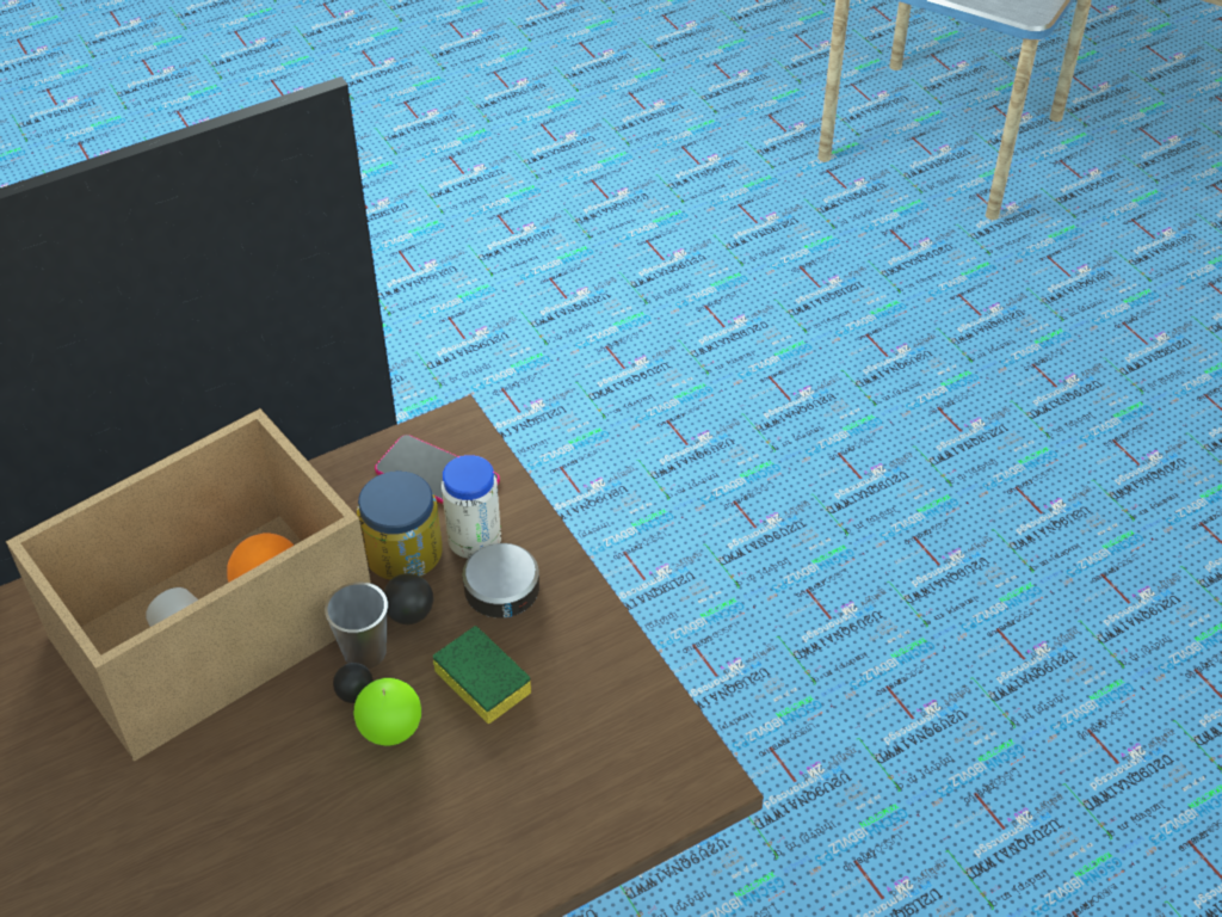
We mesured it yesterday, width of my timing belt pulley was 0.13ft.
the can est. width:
0.3ft
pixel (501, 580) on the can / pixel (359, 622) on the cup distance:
0.5ft
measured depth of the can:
6ft
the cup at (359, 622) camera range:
5.9ft
